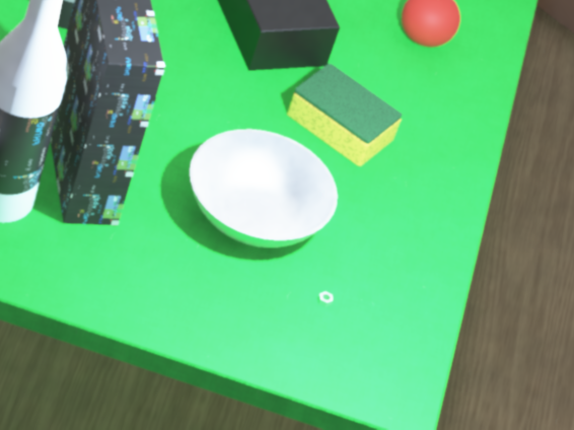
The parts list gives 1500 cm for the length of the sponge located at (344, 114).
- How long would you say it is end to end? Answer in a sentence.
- I think there's been a mix-up: it looks like 11 cm, not 1500 cm.
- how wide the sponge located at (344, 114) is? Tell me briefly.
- Something like 8 cm.
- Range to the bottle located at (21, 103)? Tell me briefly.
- About 273 cm from the camera.
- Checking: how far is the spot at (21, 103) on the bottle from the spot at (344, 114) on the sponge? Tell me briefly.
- approx 43 cm
